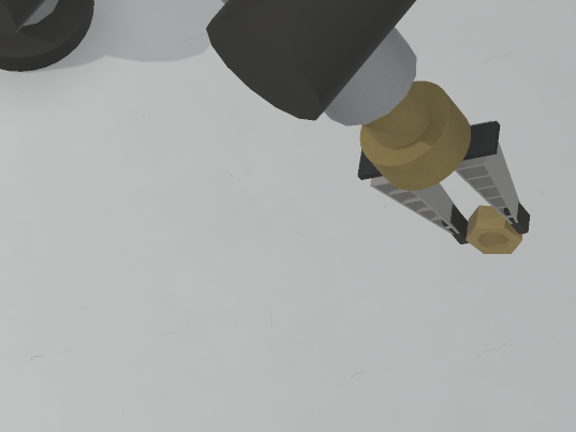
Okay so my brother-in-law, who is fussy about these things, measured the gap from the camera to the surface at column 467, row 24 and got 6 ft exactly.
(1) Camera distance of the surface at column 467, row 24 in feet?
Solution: 6 ft.
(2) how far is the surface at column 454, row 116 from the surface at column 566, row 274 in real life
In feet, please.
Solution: Roughly 1 ft.
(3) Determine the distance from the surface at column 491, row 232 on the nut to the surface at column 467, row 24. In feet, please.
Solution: Roughly 1 ft.
